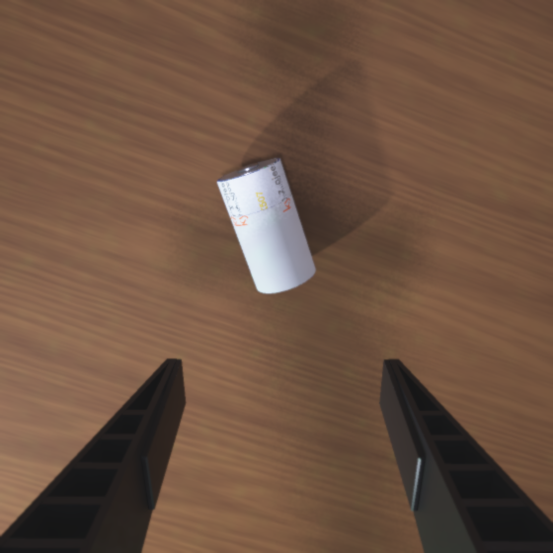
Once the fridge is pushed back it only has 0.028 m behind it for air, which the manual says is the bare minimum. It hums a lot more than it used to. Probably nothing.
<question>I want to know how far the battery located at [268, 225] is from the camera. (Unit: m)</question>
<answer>0.226</answer>
